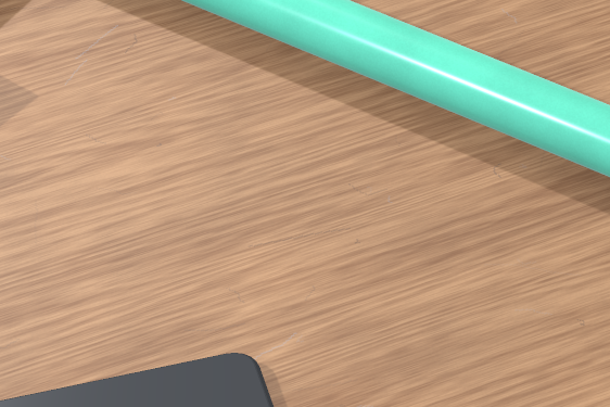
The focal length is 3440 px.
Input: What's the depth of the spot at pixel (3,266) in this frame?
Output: 125.4 cm.
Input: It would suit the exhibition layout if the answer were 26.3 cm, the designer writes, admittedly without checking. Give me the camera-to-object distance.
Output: 125.4 cm.
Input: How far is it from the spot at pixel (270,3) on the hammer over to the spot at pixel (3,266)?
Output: 15.6 cm.
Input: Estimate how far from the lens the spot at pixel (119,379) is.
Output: 119.9 cm.
